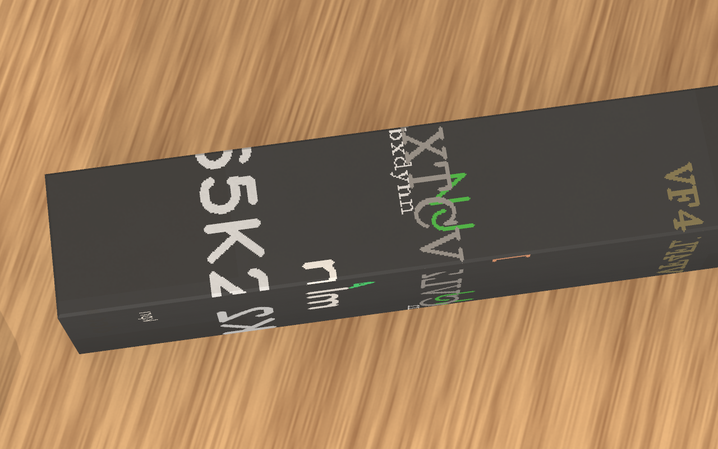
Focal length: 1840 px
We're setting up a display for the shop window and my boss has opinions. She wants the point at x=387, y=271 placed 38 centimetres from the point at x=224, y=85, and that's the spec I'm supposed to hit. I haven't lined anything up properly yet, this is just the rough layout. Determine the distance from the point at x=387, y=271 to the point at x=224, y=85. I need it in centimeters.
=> ~9.6 centimetres
